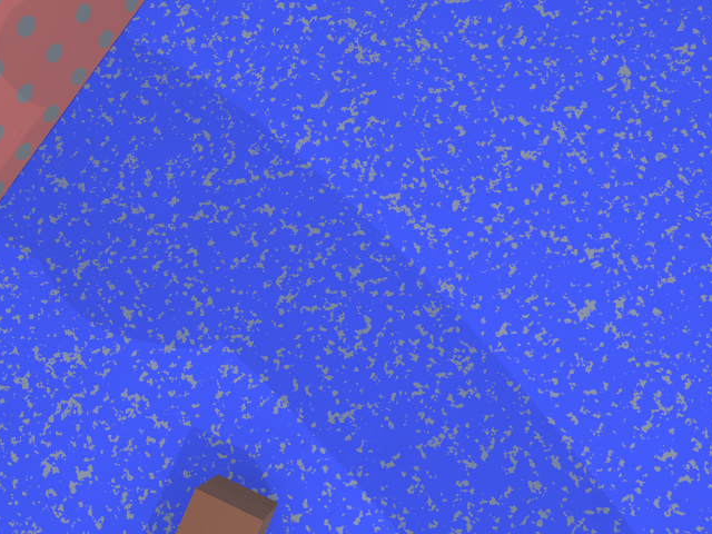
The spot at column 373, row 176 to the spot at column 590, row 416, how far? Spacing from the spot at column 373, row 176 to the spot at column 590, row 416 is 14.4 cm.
14.4 cm

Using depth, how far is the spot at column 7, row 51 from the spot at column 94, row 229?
29.1 cm

